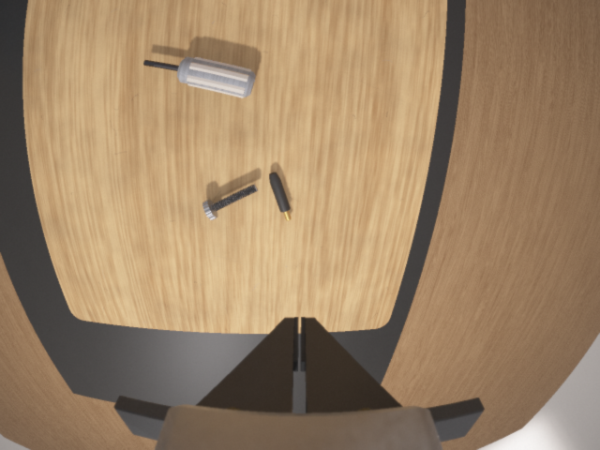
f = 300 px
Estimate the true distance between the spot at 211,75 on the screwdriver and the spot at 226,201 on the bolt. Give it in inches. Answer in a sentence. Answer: The straight-line distance between the spot at 211,75 on the screwdriver and the spot at 226,201 on the bolt is 4.3 inches.
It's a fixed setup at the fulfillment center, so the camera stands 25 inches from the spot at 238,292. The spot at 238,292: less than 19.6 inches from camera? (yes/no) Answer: no
